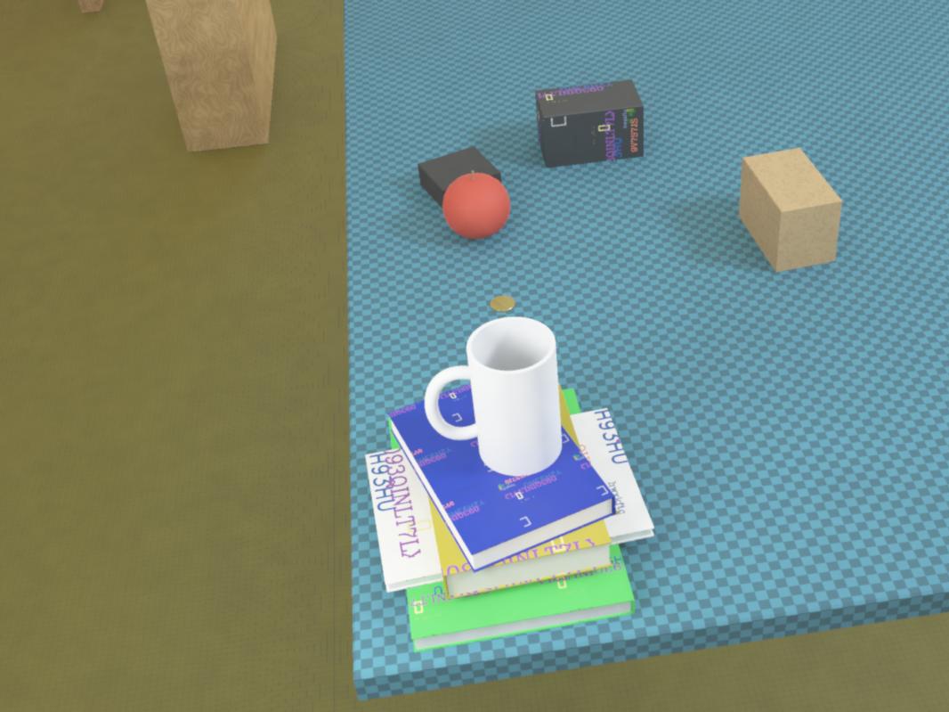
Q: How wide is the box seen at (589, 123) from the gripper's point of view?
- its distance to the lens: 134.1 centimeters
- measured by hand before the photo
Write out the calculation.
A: Distance from the camera ≈ 134.1 cm (given)
Opposite edges: (538, 129), (643, 117)
Apparent size = √((643 - 538)² + (129 - 117)²) = 106 px
Focal length ≈ 1210 px
Physical size = distance from the camera × apparent size / focal length = 134.1 × 106 / 1210 = 11.7 cm
